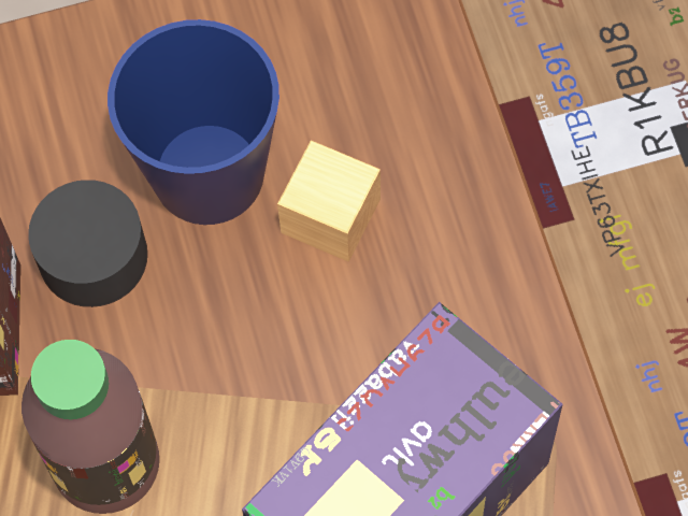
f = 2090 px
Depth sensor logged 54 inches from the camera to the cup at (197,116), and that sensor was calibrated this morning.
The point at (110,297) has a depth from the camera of 52.4 inches.
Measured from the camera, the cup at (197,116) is 54 inches away.
